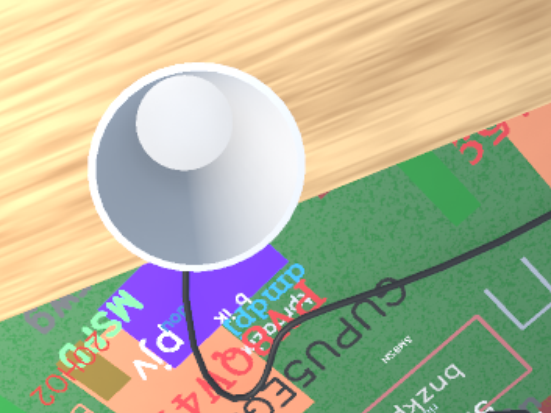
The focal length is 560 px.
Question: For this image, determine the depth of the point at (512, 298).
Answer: approx. 15.4 inches

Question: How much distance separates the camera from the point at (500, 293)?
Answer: approx. 15.3 inches

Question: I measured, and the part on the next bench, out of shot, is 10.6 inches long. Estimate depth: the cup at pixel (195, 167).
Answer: approx. 12.2 inches

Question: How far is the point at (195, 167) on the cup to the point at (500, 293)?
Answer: approx. 8.5 inches

